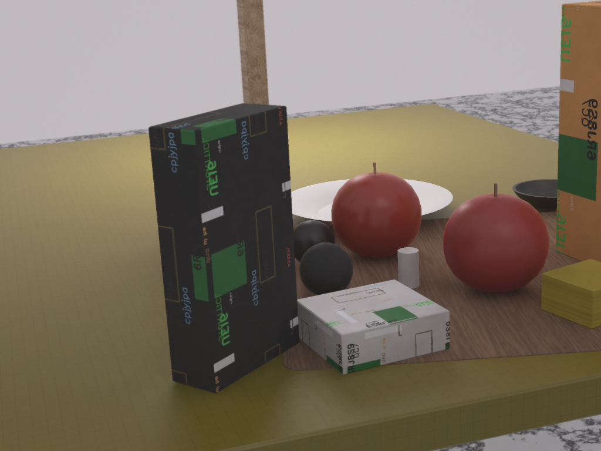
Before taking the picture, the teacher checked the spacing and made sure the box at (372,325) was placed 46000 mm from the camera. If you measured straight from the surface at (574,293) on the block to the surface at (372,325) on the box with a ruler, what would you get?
They're about 158 mm apart.

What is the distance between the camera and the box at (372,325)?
I think there's been a mix-up: it looks like 625 mm, not 46000 mm.

